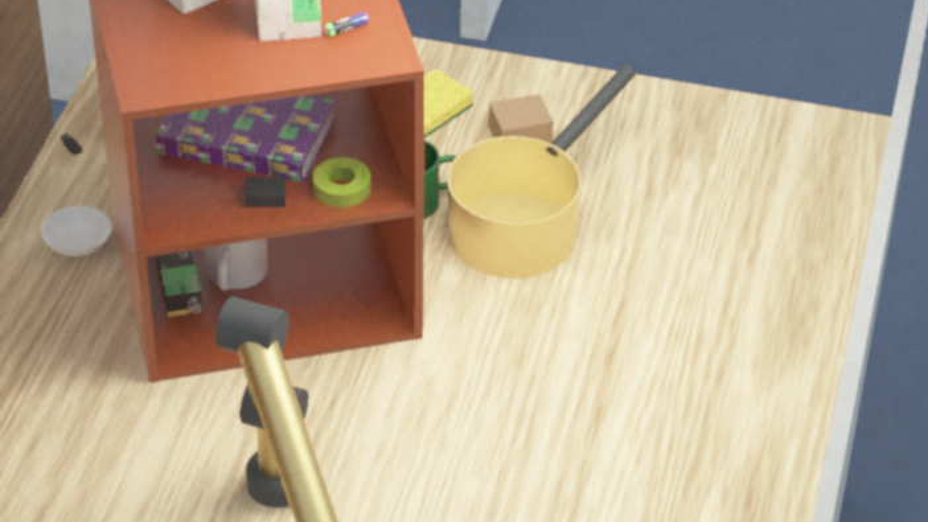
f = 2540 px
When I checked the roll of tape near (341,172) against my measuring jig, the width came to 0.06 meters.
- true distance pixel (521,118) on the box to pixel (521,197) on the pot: 0.11 meters
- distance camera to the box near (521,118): 3.11 meters
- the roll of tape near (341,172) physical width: 0.06 meters
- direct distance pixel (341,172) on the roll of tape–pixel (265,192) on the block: 0.09 meters
